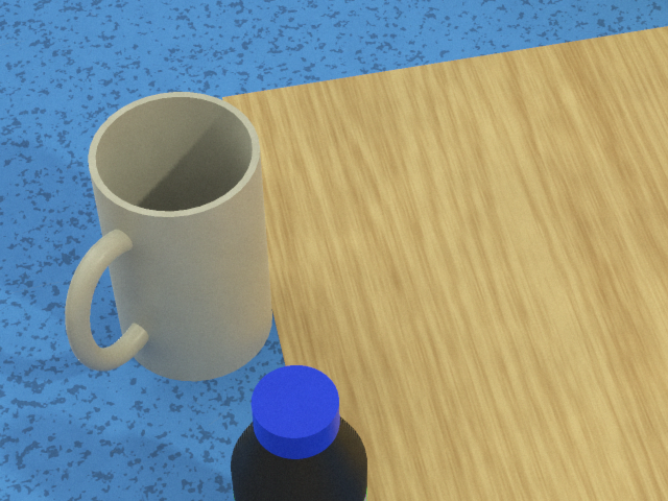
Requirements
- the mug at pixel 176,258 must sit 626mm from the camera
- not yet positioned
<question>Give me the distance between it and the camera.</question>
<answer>about 634mm</answer>
